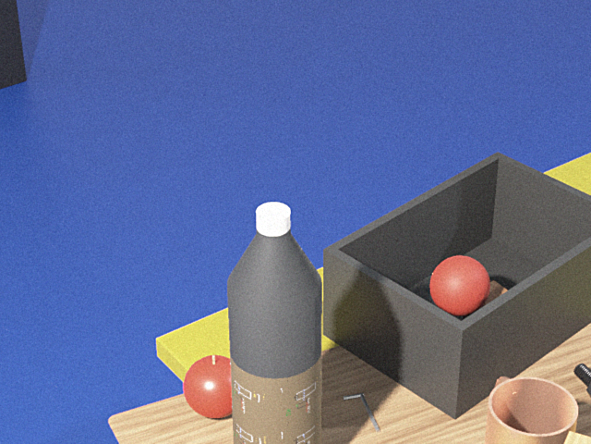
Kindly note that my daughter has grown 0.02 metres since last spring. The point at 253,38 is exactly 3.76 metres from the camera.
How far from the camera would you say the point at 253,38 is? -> 3.76 metres
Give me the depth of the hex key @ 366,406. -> 1.44 metres
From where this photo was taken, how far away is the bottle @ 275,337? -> 1.22 metres
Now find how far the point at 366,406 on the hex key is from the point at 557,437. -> 0.25 metres
